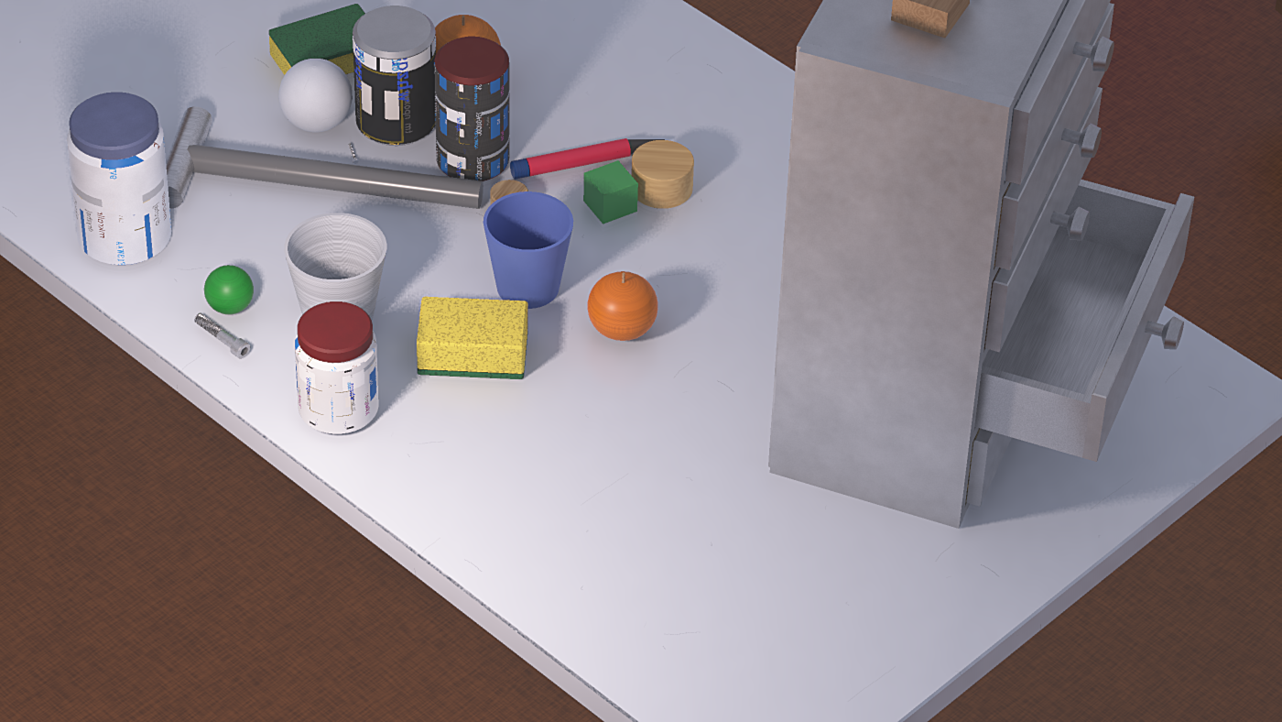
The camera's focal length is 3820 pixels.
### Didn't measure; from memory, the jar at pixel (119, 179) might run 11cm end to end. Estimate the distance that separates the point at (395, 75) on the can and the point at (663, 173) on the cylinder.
roughly 25cm

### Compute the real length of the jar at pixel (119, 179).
Looks like 15cm.

